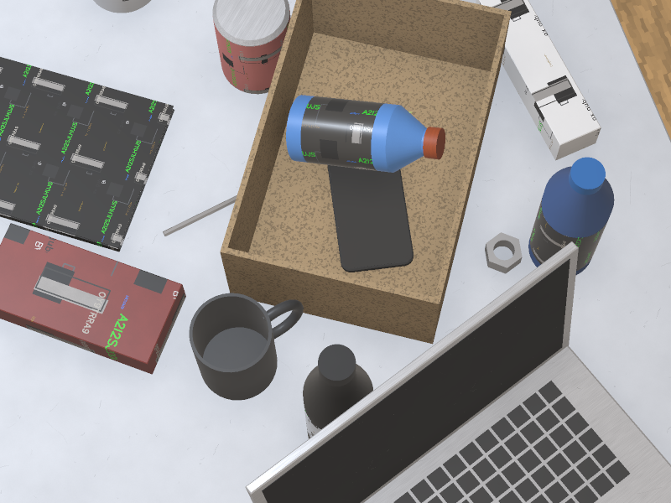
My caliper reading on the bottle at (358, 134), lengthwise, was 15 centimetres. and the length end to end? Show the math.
True size = 15.0 cm (from the question)
There's nothing to calculate: the length is 15.0 cm.
